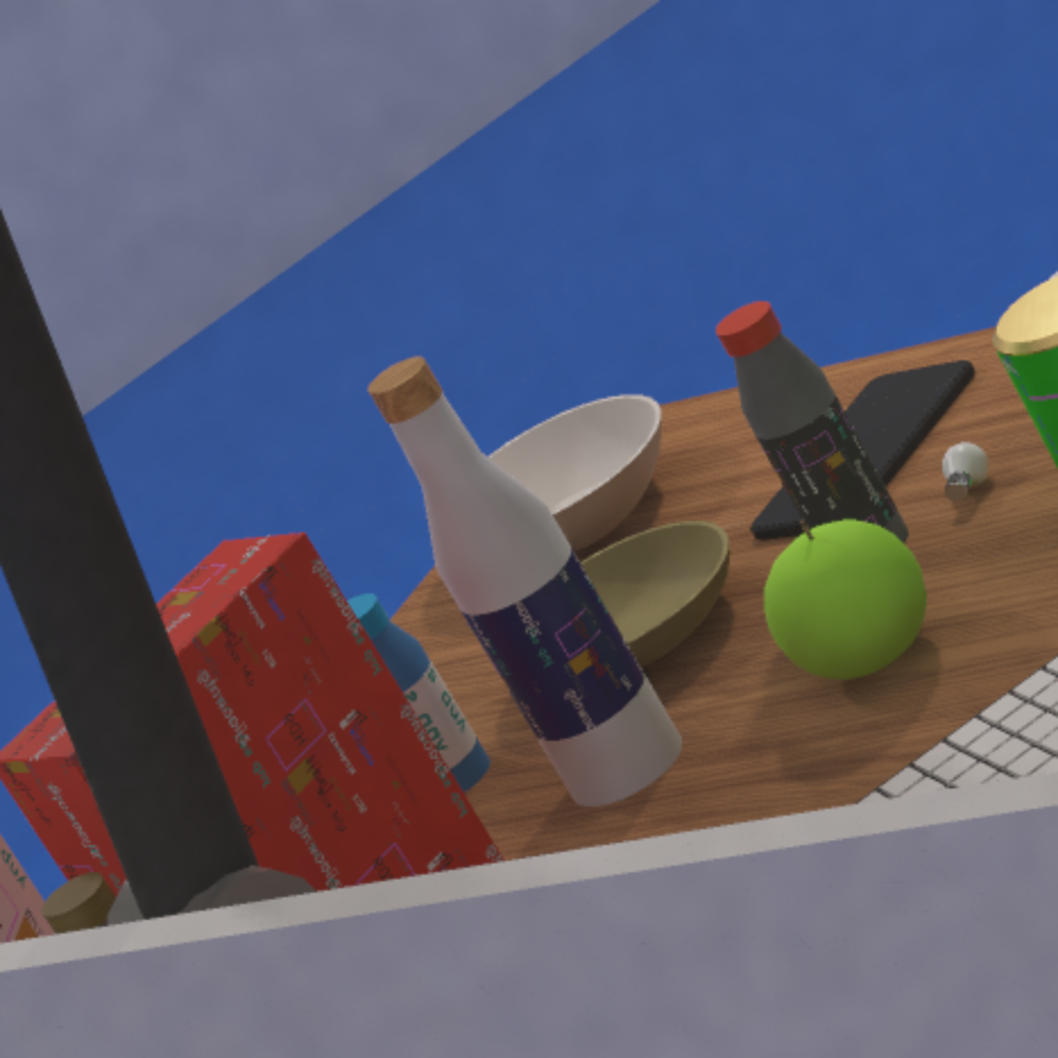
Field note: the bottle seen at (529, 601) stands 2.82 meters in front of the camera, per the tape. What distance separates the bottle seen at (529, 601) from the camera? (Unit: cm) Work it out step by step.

Distance = 282.0 cm (given)
Answer: 282.0 cm
